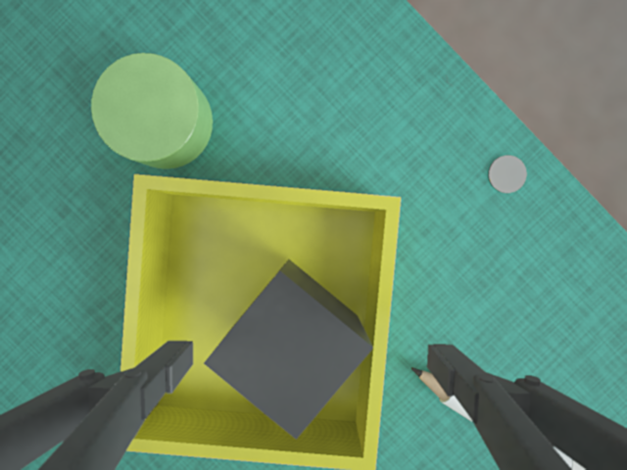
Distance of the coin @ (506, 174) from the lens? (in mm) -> 217
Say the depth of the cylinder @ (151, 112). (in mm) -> 191
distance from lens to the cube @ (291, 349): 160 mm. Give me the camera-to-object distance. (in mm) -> 160
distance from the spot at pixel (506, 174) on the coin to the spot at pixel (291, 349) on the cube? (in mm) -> 172
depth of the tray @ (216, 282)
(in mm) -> 217
